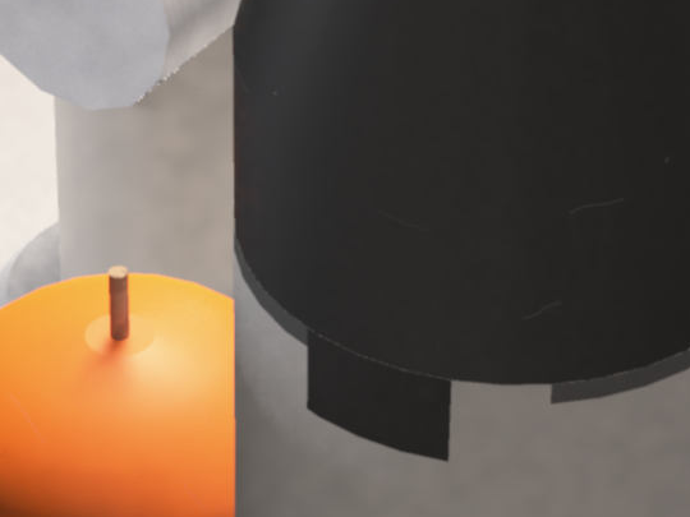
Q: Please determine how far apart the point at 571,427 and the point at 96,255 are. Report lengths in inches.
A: ~25.3in
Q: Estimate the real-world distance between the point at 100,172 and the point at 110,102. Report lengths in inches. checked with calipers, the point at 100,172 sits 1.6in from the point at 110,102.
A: 1.6in
